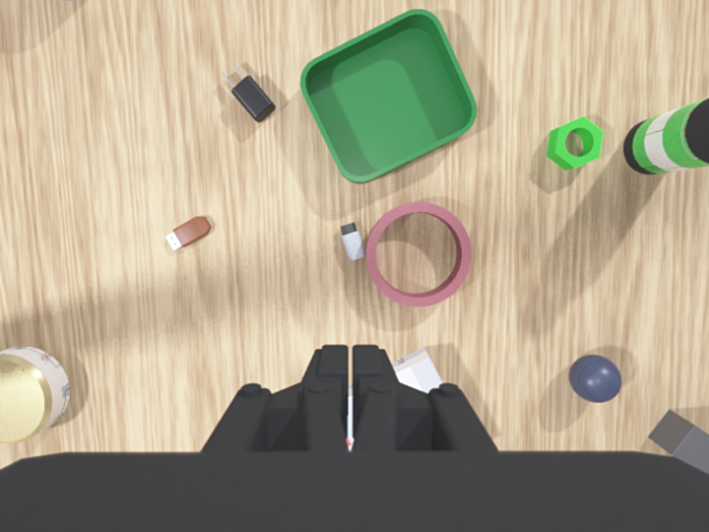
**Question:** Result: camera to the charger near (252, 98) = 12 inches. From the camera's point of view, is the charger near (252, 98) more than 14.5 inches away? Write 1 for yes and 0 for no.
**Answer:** 0

